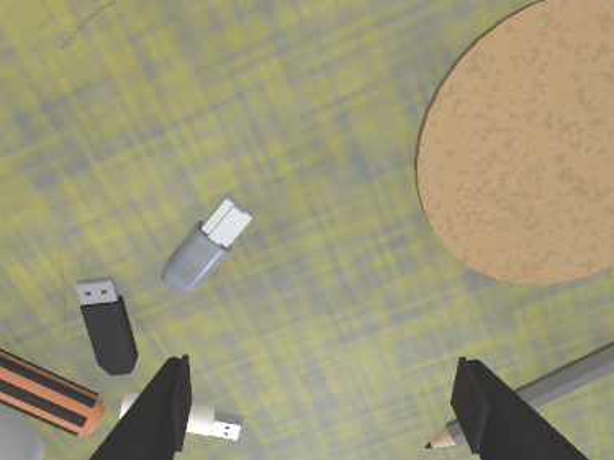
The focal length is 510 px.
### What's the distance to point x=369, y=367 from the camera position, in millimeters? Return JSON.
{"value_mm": 217}

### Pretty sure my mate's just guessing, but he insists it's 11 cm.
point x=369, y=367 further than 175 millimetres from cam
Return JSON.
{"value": true}

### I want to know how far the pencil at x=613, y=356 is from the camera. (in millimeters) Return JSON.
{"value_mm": 213}

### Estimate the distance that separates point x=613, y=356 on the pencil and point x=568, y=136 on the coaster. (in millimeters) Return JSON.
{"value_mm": 96}

